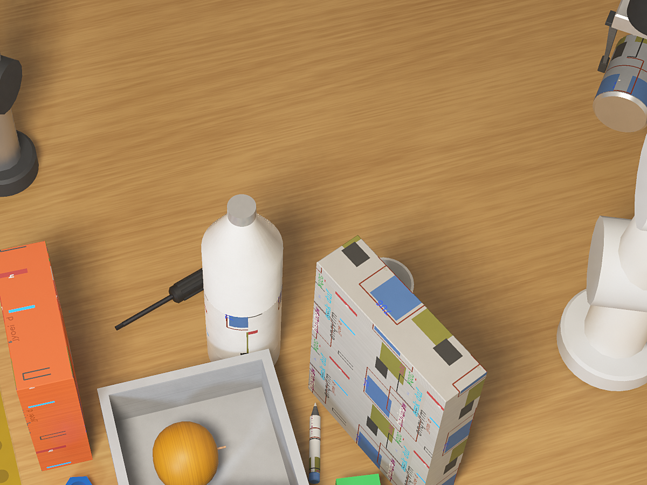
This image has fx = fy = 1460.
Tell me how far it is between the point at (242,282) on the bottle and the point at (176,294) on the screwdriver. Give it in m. My estimate is 0.25m.
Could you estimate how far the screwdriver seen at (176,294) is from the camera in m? 1.78m from the camera.
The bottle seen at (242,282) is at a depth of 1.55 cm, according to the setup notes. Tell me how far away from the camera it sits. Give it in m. It looks closer to 1.55m, so I'd double-check that 1.55 cm.
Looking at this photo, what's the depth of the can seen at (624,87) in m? Its depth is about 1.81m.
